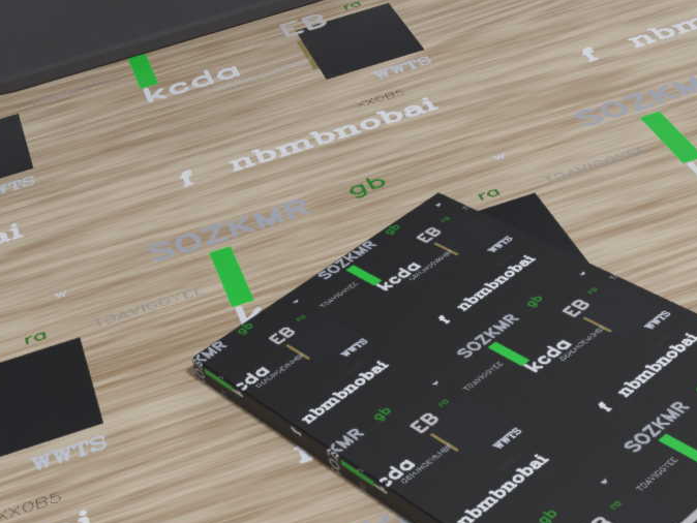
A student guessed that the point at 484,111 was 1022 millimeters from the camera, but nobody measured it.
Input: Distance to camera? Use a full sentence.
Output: The camera sees the point at 484,111 at a depth of 741 millimeters.
